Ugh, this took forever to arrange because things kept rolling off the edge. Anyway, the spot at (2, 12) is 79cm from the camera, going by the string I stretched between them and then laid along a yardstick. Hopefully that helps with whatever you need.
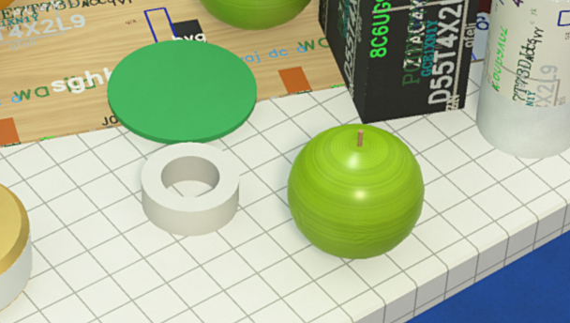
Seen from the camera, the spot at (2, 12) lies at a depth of 79cm.
